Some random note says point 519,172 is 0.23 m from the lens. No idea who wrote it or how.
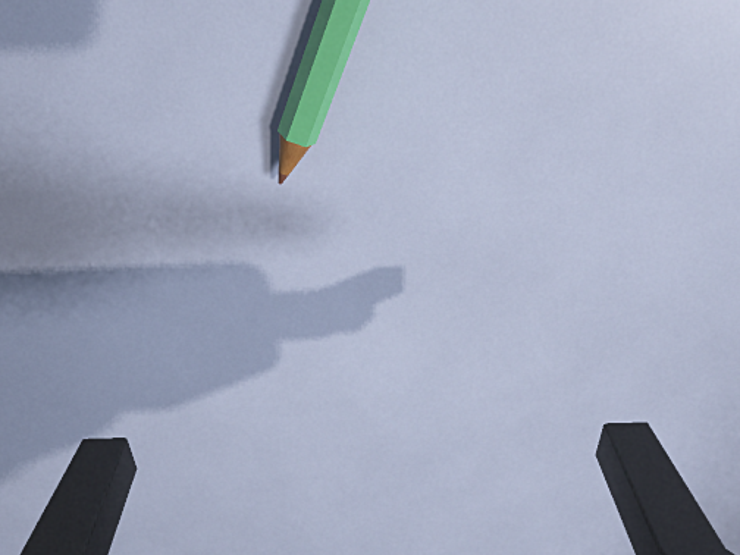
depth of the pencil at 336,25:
0.14 m
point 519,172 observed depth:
0.17 m
